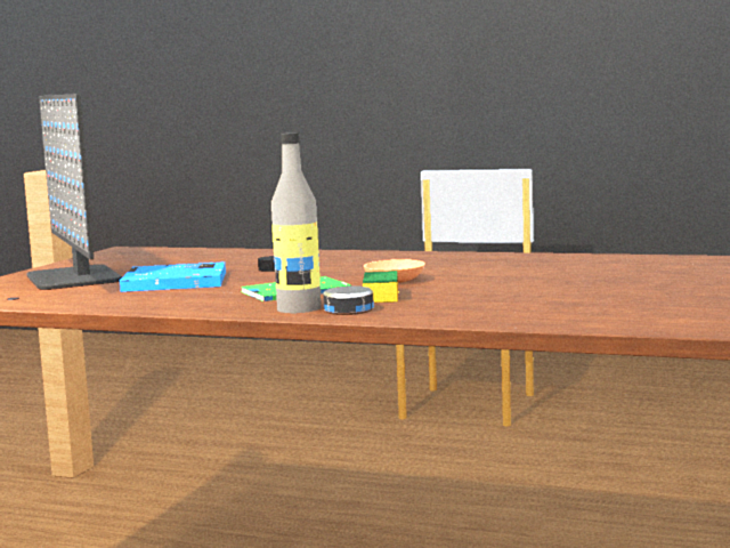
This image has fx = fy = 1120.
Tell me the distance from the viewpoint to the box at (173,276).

It's about 2.19m away.

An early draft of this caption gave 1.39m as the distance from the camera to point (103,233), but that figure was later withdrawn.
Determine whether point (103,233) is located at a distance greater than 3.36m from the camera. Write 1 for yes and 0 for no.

1

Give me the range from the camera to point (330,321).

It's 1.82m away.

